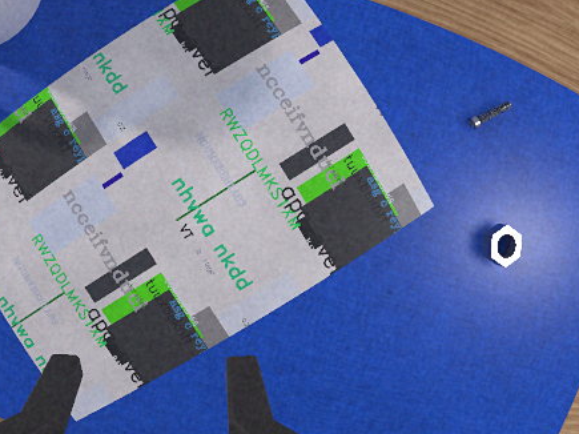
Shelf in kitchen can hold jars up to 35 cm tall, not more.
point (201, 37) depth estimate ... 29 cm
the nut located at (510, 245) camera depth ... 31.7 cm
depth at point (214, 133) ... 29.5 cm
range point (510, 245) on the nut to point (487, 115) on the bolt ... 9.3 cm
